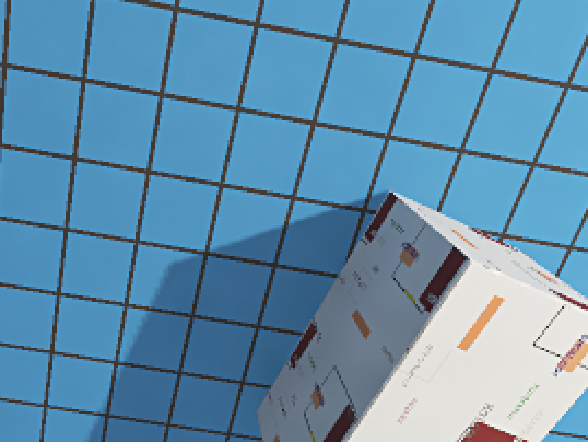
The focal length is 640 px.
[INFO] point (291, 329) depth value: 29.6 centimeters.
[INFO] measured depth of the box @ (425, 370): 21.9 centimeters.
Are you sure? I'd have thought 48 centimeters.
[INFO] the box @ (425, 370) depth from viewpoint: 21.9 centimeters.
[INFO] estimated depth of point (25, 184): 25.4 centimeters.
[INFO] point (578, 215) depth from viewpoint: 30.3 centimeters.
